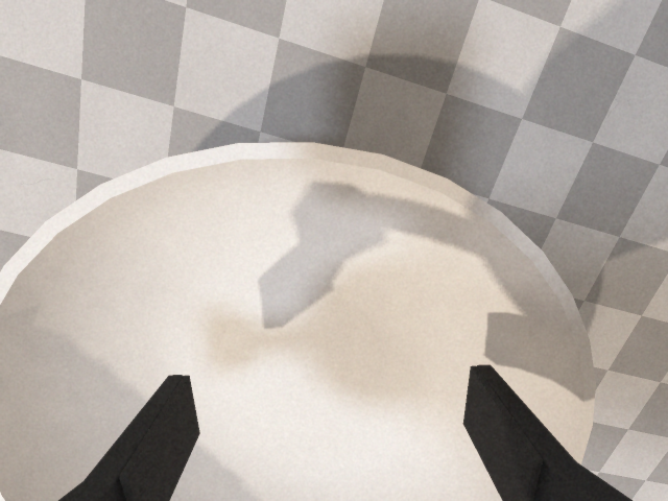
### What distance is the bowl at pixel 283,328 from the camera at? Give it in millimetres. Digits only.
116

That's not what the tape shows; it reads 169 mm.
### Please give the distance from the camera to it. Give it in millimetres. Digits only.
169

